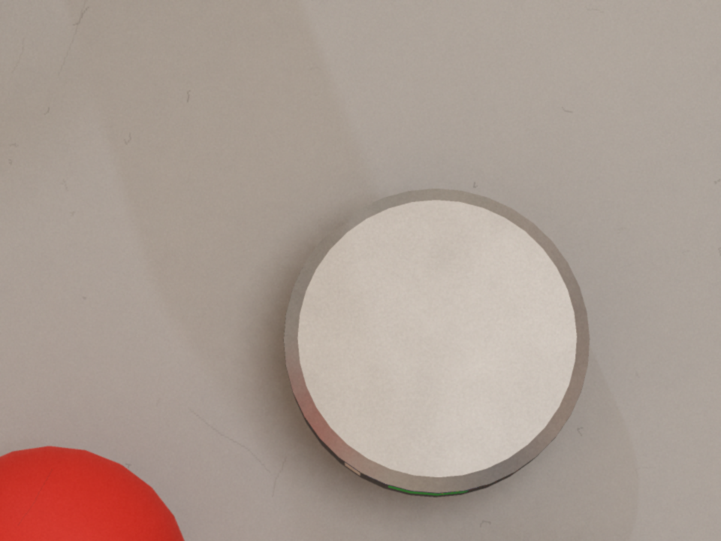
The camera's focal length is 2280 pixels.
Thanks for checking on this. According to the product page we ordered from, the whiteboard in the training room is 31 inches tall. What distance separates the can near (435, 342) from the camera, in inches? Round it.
25 inches
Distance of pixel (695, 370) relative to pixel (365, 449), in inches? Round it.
4 inches
